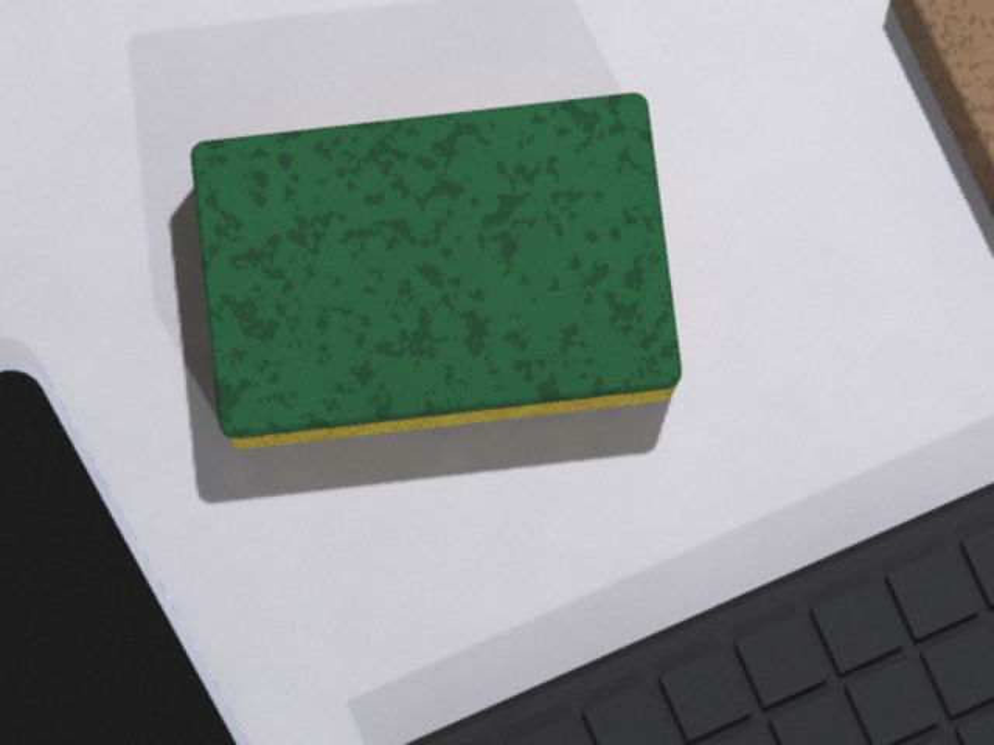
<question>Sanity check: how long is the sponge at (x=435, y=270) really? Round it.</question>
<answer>Roughly 0.11 metres</answer>
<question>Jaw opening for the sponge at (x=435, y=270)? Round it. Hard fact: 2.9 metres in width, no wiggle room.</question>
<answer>That 2.9 metres doesn't fit this picture. I'd estimate 0.07 metres.</answer>
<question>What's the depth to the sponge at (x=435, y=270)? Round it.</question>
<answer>Roughly 0.66 metres</answer>
